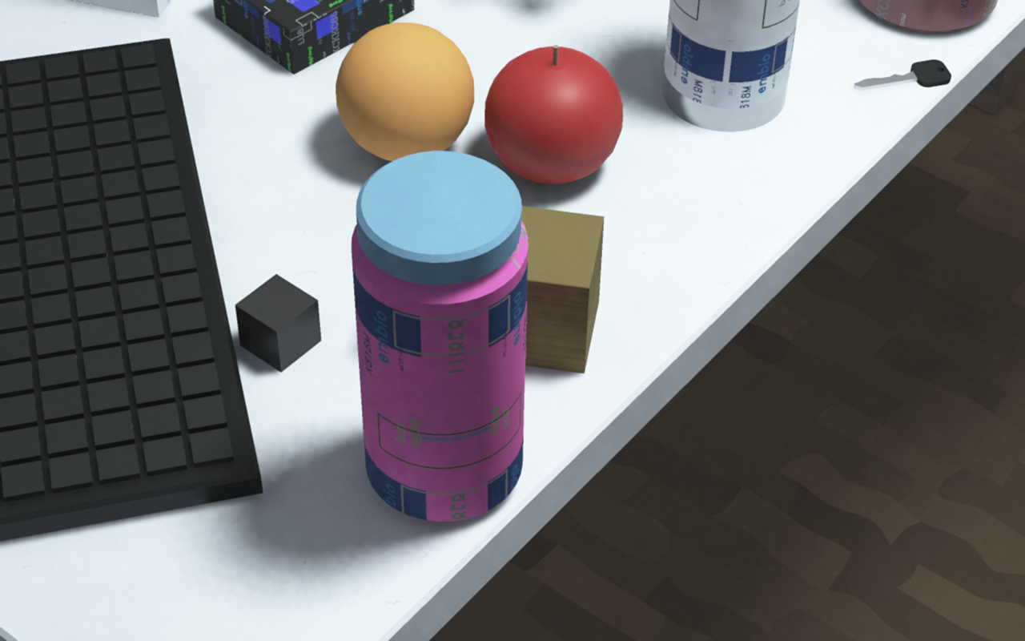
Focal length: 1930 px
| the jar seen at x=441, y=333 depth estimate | 27.6 in |
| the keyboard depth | 33.4 in |
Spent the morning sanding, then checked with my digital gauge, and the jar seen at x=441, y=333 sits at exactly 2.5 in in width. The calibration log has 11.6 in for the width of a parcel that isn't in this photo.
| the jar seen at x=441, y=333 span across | 2.5 in |
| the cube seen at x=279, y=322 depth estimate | 32.7 in |
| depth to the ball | 35.3 in |
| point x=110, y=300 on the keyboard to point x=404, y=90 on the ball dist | 6.6 in |
